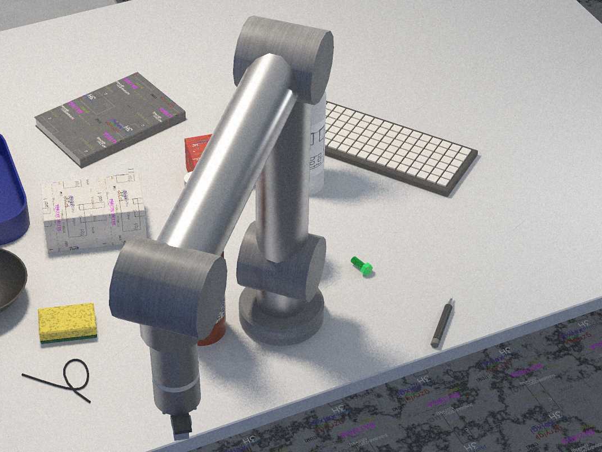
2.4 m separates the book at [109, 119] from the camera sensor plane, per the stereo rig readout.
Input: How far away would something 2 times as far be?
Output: 4.8 m
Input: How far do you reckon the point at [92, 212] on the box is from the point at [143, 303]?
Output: 0.64 m
